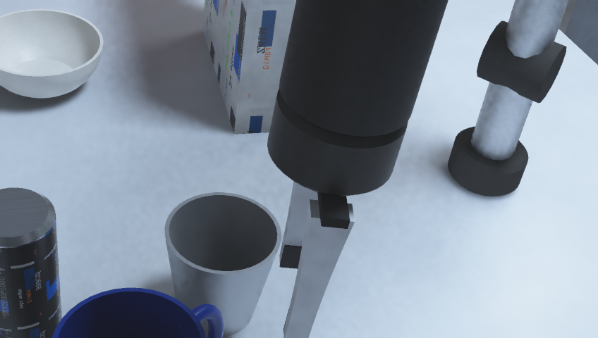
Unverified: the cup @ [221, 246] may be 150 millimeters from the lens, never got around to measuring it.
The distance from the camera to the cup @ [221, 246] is 699 millimeters.
